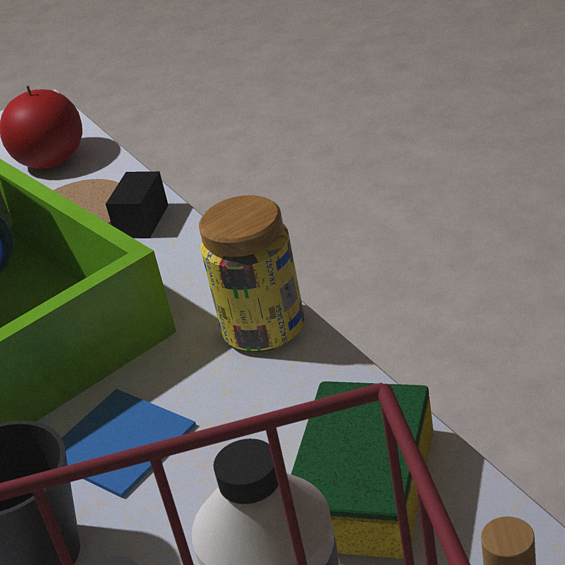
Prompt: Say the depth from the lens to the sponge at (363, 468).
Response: 67.3 centimetres

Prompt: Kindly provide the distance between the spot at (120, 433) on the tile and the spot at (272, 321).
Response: 13 centimetres

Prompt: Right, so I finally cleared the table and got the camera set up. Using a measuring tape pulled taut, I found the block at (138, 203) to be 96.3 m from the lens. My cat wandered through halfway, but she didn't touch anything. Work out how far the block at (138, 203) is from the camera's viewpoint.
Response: I think there's been a mix-up: it looks like 96.3 centimetres, not 96.3 m.

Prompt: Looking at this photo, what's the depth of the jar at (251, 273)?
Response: 78.9 centimetres

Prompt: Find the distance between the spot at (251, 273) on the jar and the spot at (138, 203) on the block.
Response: 20.9 centimetres

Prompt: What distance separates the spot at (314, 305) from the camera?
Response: 208.9 centimetres

